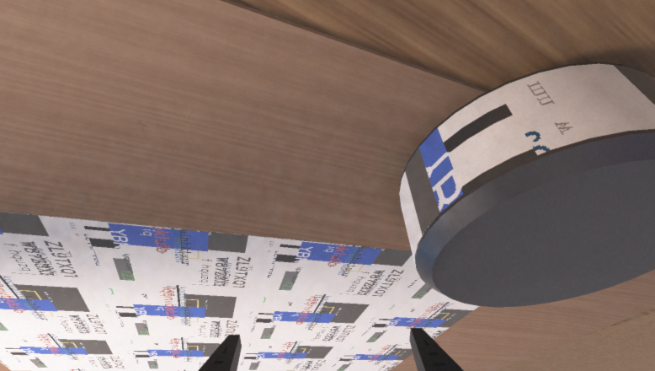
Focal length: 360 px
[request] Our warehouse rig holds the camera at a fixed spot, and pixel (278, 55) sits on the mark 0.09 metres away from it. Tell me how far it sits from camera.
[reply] 0.09 metres
